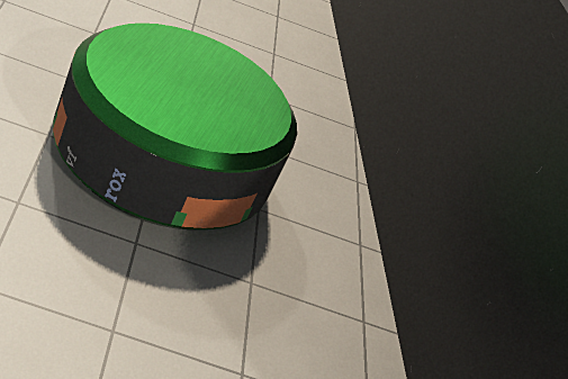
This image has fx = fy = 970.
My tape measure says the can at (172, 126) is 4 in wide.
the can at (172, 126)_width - 4 in
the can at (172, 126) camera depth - 16 in
